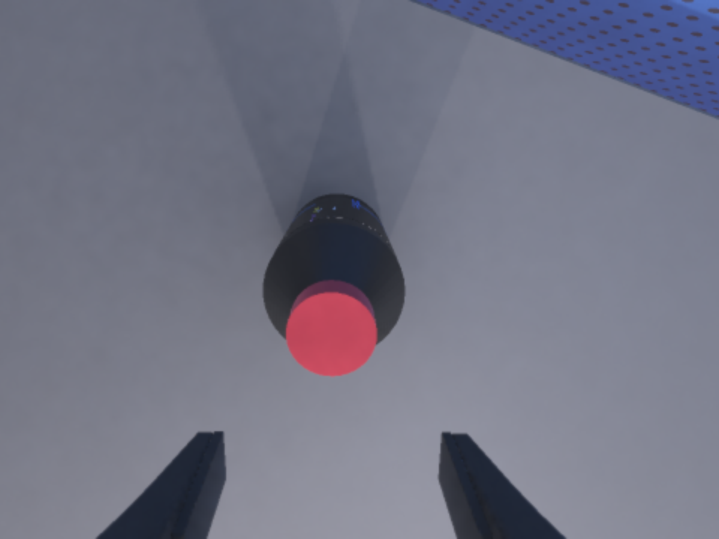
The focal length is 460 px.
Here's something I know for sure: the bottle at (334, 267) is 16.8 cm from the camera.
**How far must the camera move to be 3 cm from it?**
13.8 cm

